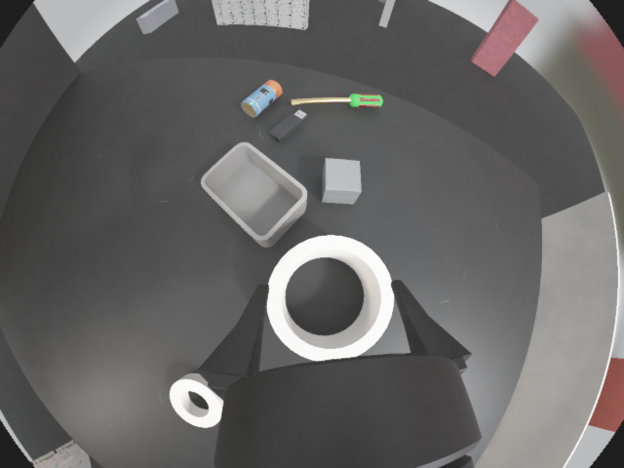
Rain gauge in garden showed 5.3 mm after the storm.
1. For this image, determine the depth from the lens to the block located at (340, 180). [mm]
199
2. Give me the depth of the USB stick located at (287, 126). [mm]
237
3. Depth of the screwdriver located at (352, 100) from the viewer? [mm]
249
